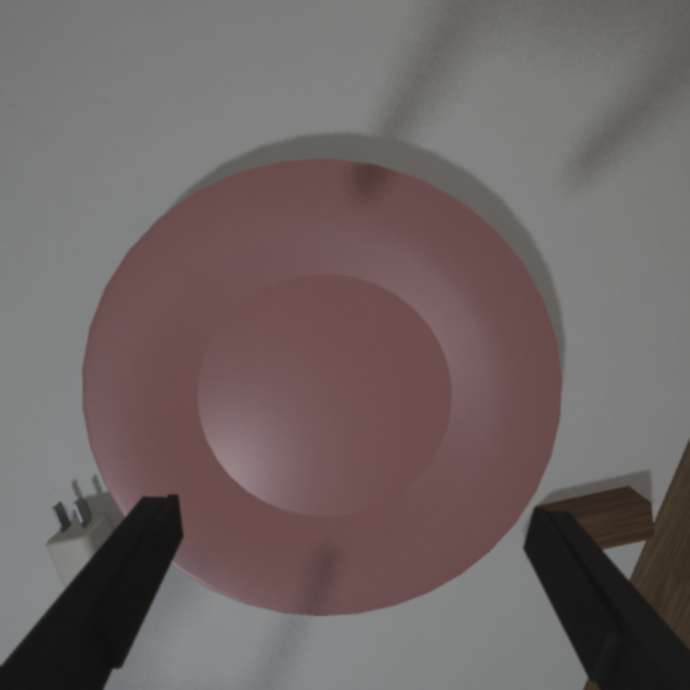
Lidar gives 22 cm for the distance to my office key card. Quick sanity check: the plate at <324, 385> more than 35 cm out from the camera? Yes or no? No
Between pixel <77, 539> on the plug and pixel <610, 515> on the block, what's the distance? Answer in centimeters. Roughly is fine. Approximately 30 cm
